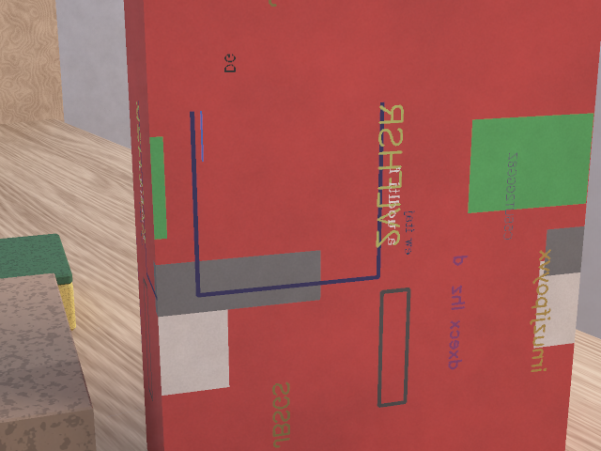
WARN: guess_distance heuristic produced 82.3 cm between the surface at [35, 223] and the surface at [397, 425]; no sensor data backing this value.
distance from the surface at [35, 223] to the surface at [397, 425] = 47.1 cm
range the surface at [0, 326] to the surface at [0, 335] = 1.1 cm
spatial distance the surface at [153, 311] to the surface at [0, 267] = 23.4 cm
